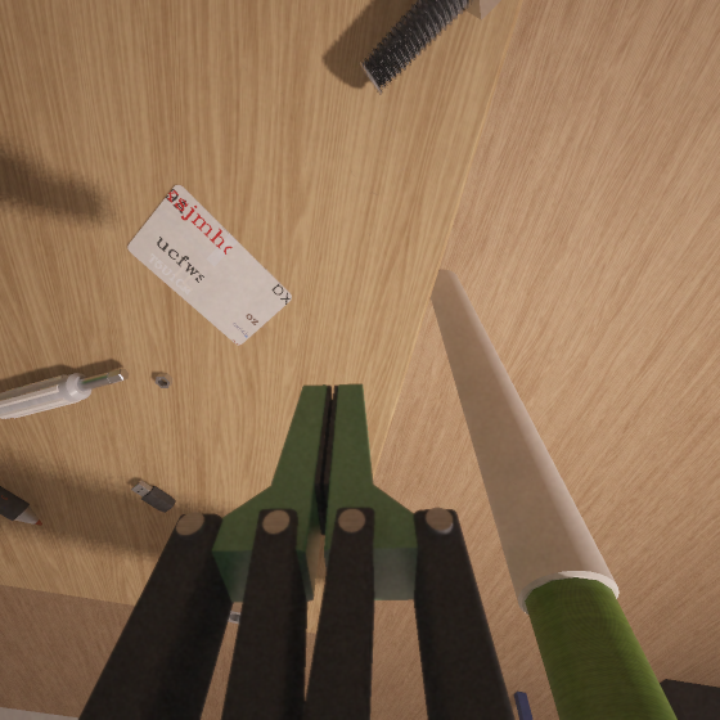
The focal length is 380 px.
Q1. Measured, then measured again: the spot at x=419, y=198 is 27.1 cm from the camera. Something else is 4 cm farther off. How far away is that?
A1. 31.1 cm

